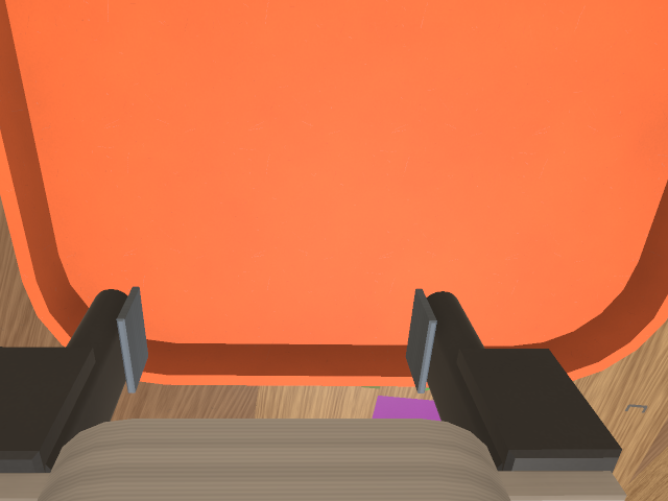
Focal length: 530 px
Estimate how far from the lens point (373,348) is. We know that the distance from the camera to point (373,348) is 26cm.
The answer is 26cm.
